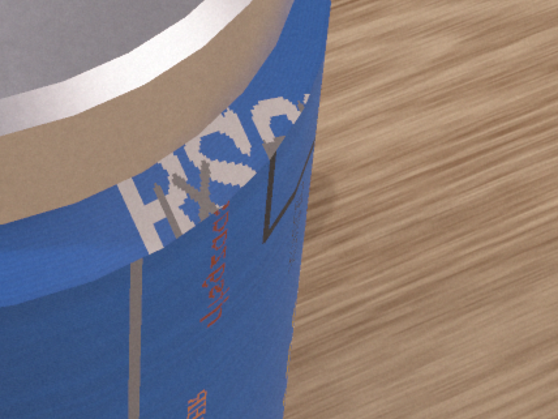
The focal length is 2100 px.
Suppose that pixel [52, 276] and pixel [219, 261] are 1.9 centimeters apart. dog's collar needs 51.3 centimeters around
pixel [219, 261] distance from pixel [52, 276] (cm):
1.9
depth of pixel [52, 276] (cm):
17.5
